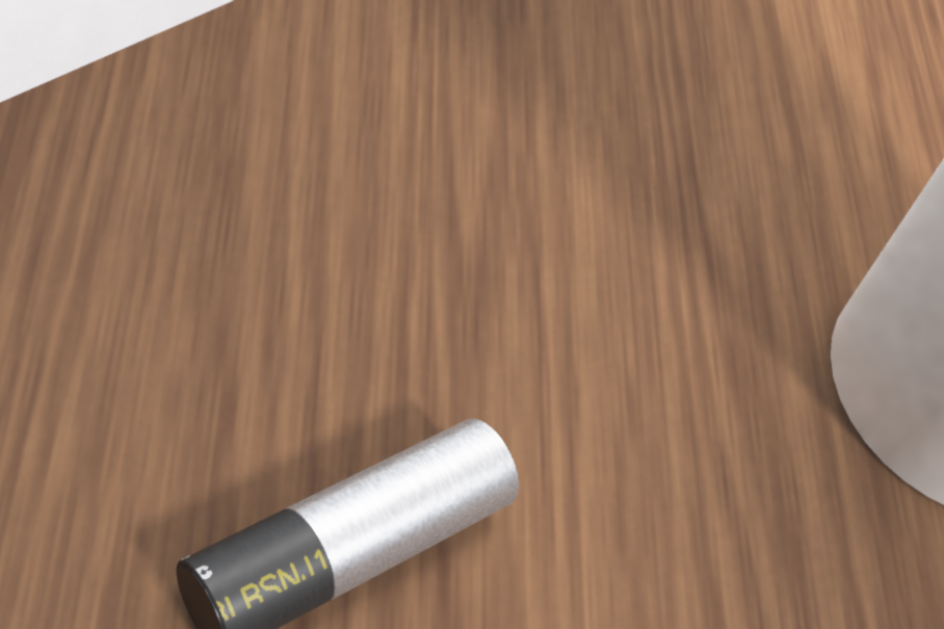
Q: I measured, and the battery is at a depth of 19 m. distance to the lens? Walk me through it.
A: 19 m can't be right, so I'll go by the picture.
Actual span ≈ 1.4 cm
Edge pixels: (327, 488), (371, 577)
Apparent span = sqrt((371 - 327)^2 + (577 - 488)^2) = 99 px
Focal length ≈ 1340 px
Depth = focal length * actual span / apparent span = 1340 * 1.4 / 99 = 18.9 cm
